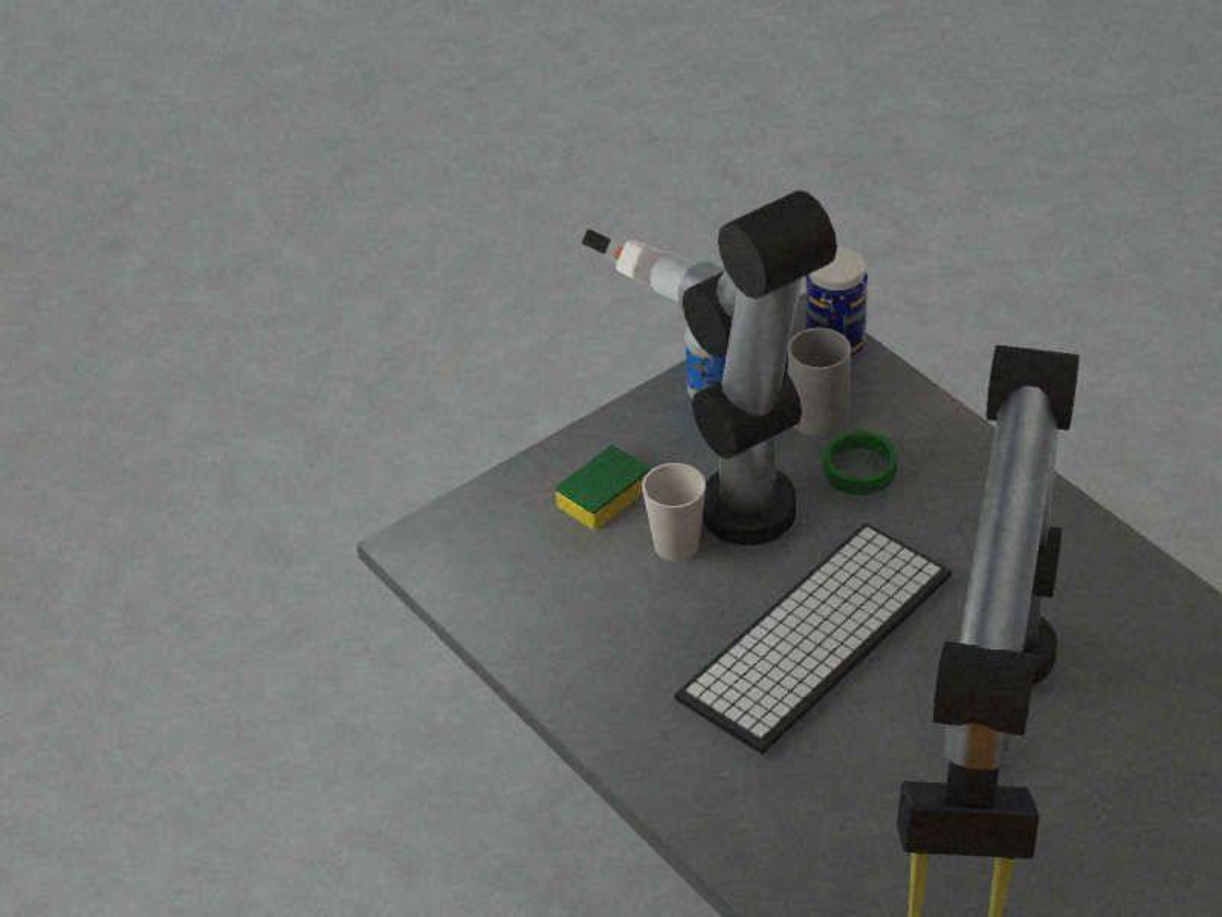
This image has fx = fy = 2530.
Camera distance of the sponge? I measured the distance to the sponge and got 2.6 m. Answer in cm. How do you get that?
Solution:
Depth ≈ 260.0 cm (given)
There's nothing to calculate: the depth is 260.0 cm.
